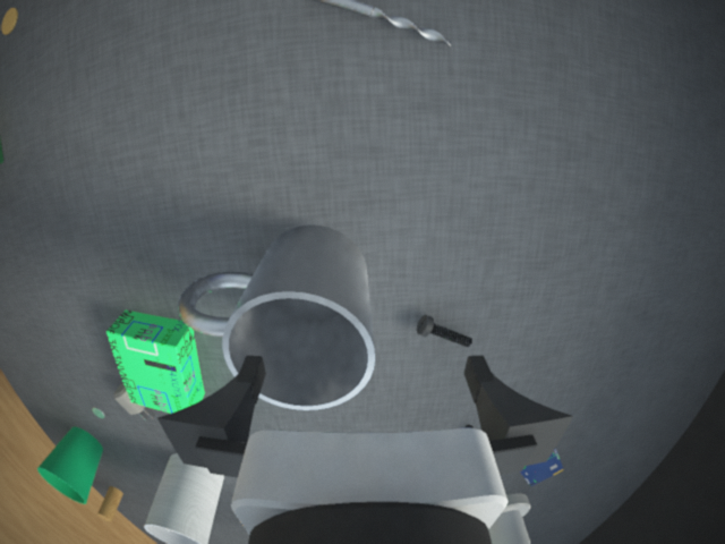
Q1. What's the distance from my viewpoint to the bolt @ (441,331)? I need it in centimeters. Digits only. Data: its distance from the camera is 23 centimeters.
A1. 23

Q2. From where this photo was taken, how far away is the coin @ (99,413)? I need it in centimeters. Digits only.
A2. 28.7

